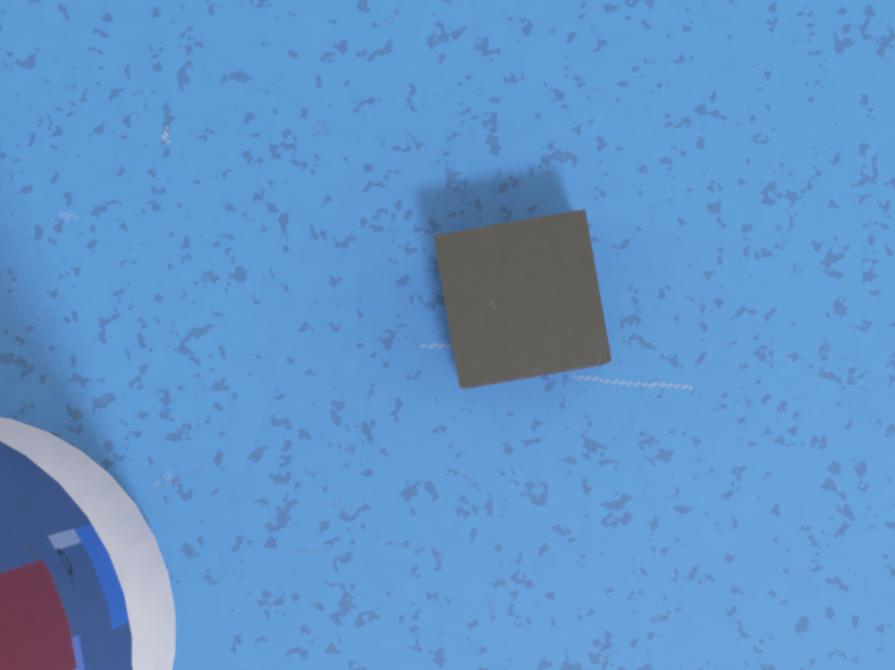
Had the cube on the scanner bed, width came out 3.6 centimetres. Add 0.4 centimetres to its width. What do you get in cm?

4

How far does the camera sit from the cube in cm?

39.9

